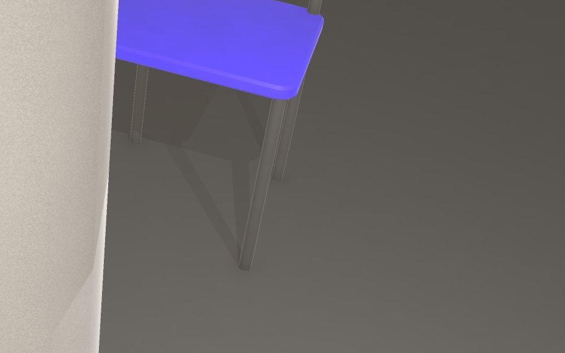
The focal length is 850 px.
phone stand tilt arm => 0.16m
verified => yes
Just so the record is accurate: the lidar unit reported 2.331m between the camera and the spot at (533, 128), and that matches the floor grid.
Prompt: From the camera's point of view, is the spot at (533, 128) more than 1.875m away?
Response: Yes

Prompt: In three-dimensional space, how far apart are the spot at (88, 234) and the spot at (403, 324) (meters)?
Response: 1.423m

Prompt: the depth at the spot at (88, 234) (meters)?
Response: 0.196m

